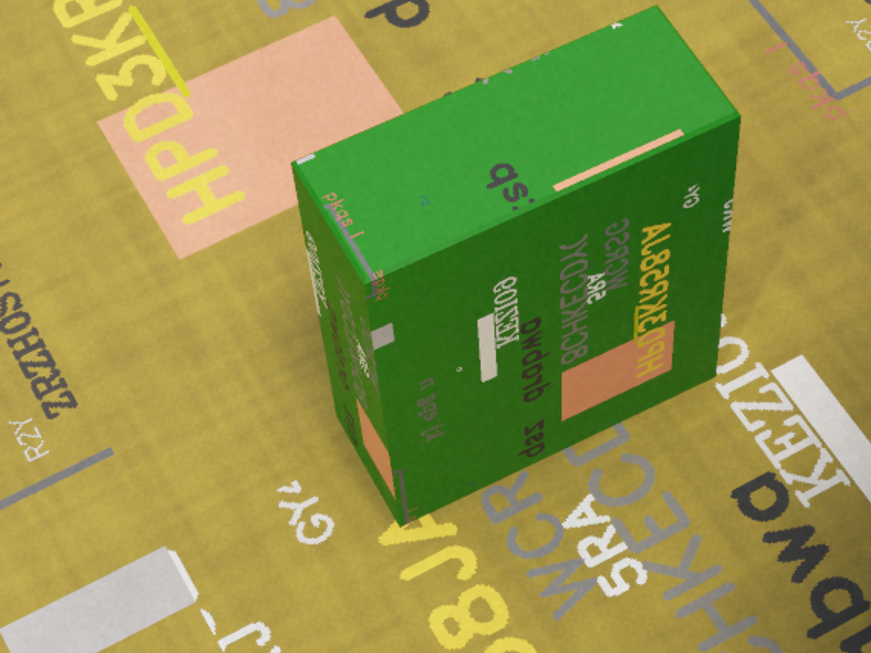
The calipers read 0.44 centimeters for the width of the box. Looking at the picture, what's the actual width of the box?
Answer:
I think there's been a mix-up: it looks like 9 centimeters, not 0.44 centimeters.
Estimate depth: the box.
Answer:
39.7 centimeters
